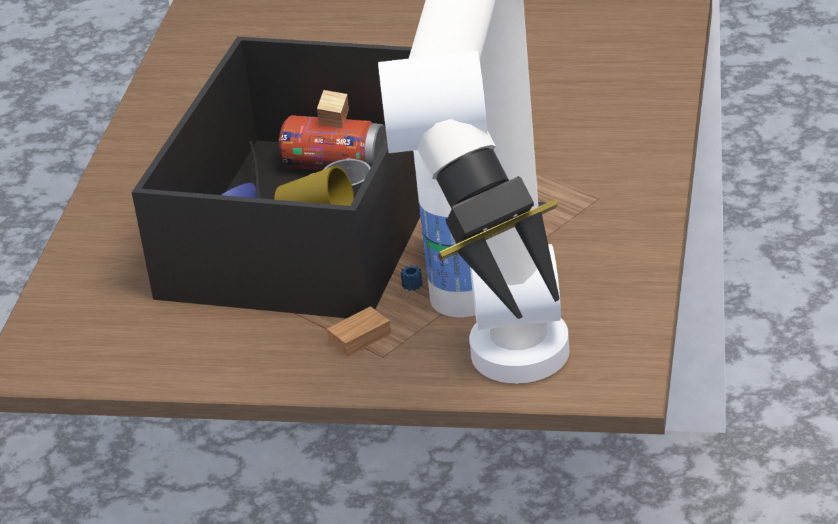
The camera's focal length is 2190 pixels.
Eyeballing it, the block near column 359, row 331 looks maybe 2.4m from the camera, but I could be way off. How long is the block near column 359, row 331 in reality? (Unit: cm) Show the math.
Distance ≈ 275.5 cm
Edges: (332, 344), (385, 317)
Size in the image = √((385 - 332)² + (344 - 317)²) = 59 px
Actual size = distance · size in the image / focal length = 275.5 · 59 / 2190 = 7.4 cm
